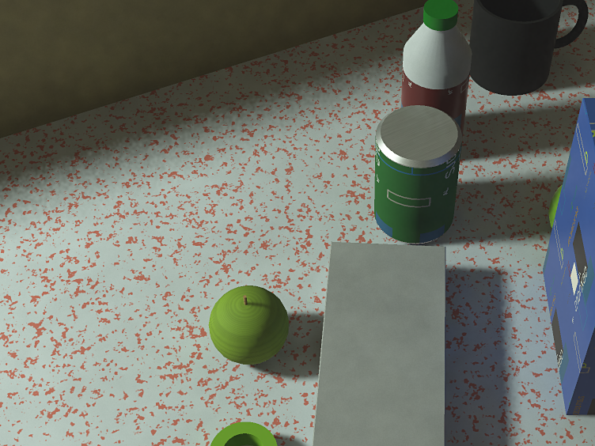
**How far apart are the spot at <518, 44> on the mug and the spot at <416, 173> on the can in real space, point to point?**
9 in.

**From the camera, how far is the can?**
33.8 in.

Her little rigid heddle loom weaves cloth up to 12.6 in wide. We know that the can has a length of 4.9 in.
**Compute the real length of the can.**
4.9 in.

